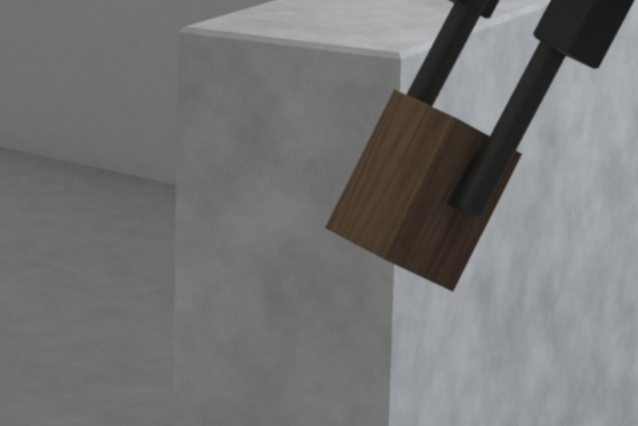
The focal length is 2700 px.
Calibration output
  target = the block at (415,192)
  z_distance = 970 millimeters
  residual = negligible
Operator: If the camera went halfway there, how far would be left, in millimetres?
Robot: 485
